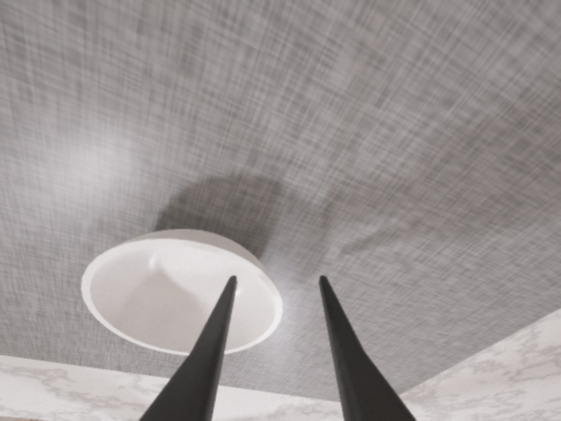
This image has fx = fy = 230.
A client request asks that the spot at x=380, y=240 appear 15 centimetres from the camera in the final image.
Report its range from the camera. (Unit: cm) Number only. 11.9
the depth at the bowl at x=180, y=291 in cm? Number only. 13
